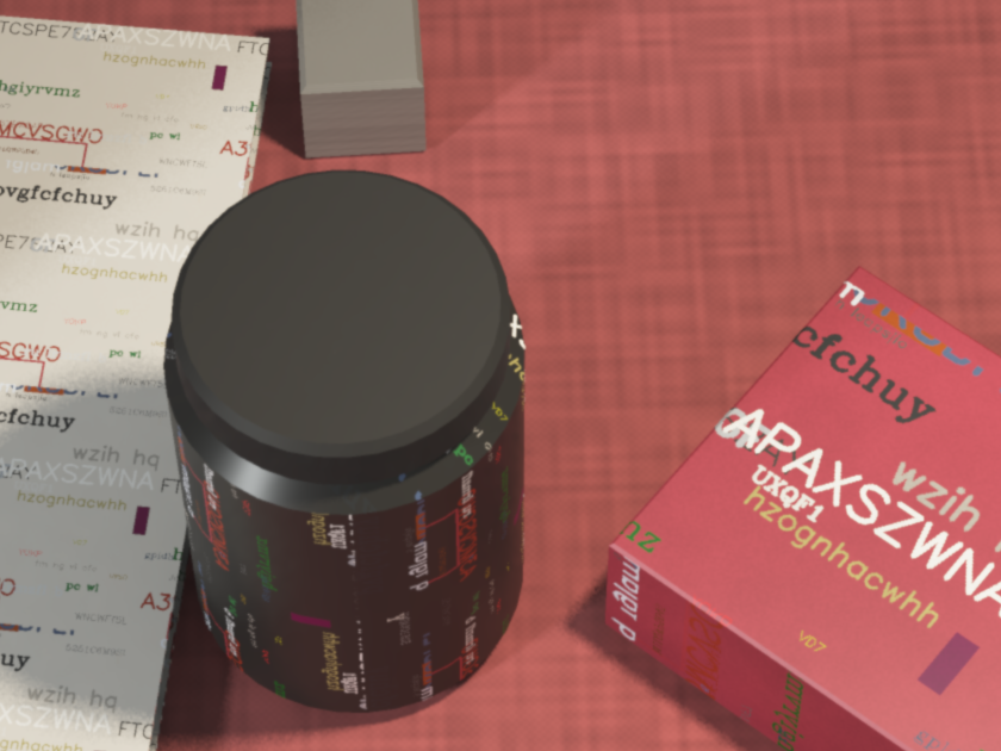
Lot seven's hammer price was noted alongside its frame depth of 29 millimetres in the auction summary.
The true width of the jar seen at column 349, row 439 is 73 millimetres.
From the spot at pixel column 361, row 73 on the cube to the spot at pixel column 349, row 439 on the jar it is 175 millimetres.
